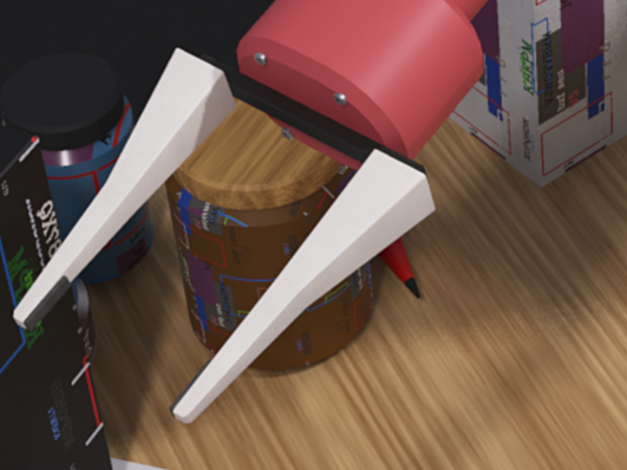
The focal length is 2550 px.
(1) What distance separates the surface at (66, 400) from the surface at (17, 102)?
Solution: roughly 174 mm
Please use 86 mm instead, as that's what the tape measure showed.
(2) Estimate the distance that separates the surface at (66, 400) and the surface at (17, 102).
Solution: 86 mm
